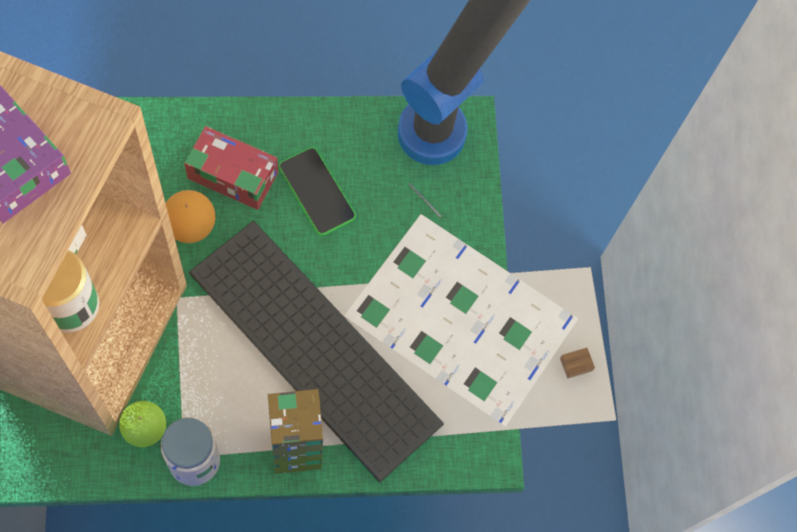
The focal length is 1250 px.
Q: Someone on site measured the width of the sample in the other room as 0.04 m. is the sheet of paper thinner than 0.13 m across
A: No.
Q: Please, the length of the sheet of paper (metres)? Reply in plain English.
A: Approximately 0.3 m.
